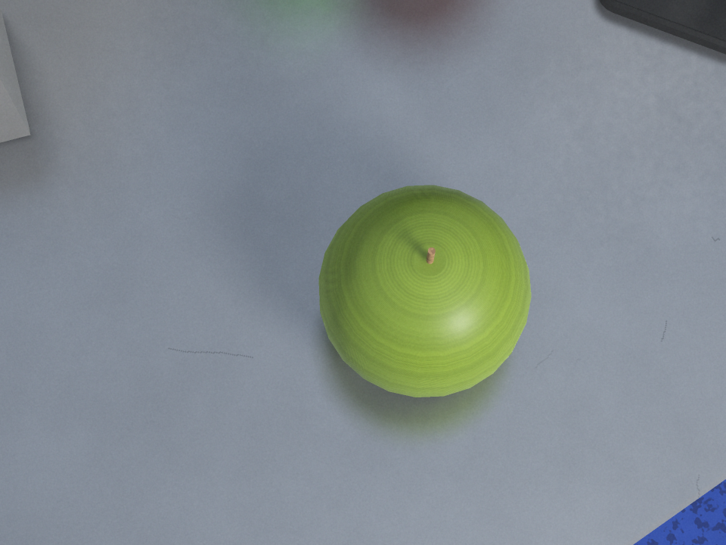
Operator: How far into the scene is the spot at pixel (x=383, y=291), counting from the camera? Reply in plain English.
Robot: The distance from the camera to the spot at pixel (x=383, y=291) is 0.46 m.
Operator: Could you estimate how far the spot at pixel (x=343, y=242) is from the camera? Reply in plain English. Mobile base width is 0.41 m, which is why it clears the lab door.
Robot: Relative to the camera, the spot at pixel (x=343, y=242) sits at a depth of 0.48 m.
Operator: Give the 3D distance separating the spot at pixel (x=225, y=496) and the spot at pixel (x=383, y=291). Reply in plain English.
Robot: The straight-line distance between the spot at pixel (x=225, y=496) and the spot at pixel (x=383, y=291) is 0.11 m.
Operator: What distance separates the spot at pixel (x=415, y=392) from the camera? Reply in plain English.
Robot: The spot at pixel (x=415, y=392) has a depth from the camera of 0.48 m.
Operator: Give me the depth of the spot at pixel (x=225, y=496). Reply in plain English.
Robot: Measured from the camera, the spot at pixel (x=225, y=496) is 0.51 m away.
